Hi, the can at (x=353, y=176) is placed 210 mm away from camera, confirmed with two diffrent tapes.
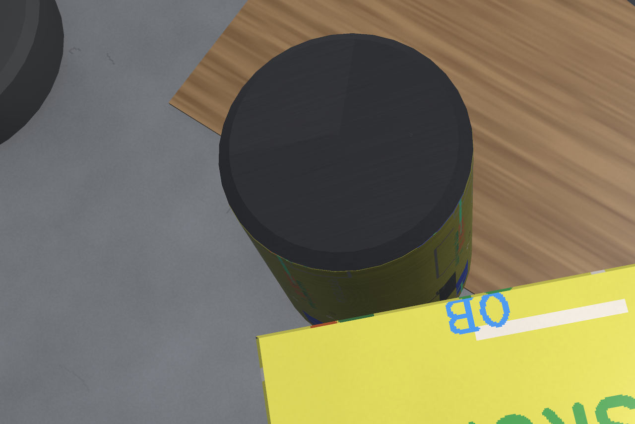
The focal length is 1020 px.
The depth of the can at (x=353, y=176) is 210 mm.
